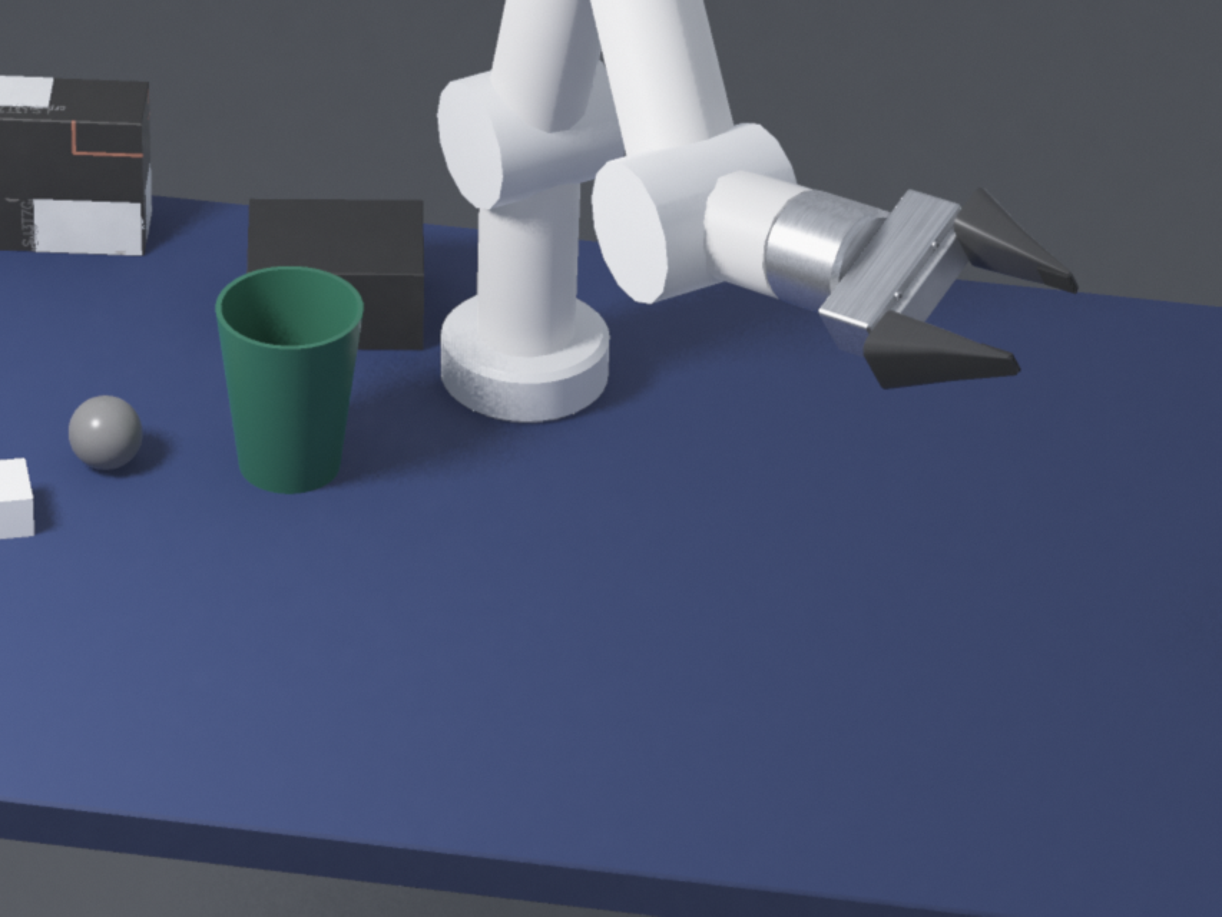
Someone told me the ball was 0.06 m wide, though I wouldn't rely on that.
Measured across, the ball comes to 0.04 m.
